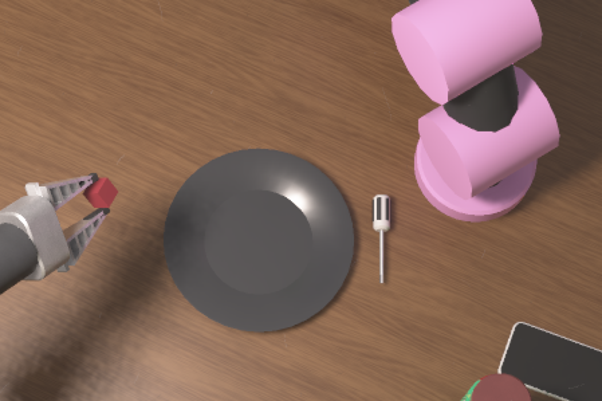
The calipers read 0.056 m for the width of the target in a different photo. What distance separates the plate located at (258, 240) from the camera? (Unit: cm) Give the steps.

Physical size ≈ 22.1 cm
Endpoints: (164, 240), (353, 240)
Size in pixels = 353 - 164 = 189 px
Focal length ≈ 1530 px
Depth = focal length * physical size / size in pixels = 1530 * 22.1 / 189 = 178.9 cm
